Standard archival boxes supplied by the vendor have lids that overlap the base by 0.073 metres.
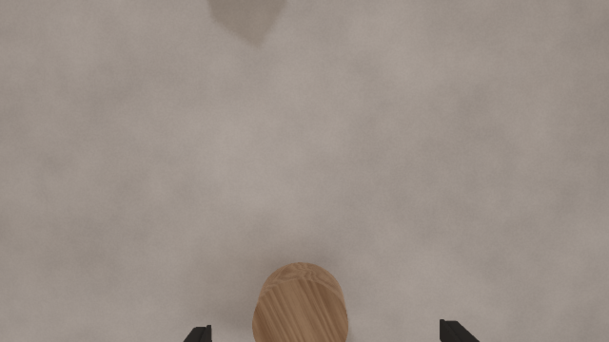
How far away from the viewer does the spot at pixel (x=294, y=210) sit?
Approximately 0.206 metres.

